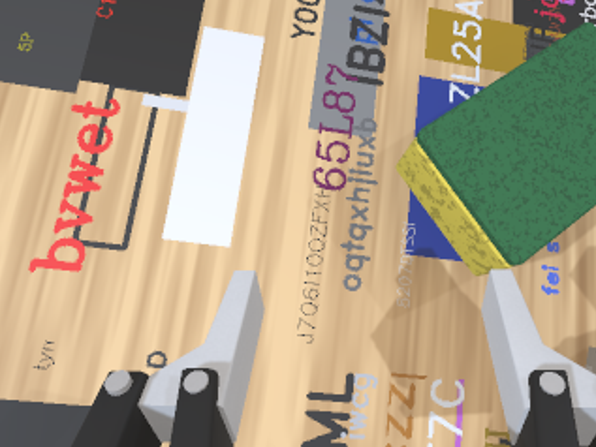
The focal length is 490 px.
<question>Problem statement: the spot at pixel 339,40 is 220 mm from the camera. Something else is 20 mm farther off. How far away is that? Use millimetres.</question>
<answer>240 mm</answer>
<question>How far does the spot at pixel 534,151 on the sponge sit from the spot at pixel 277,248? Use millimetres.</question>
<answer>106 mm</answer>
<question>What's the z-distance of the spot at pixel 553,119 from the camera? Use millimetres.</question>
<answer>172 mm</answer>
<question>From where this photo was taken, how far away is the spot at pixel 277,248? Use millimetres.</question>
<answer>199 mm</answer>
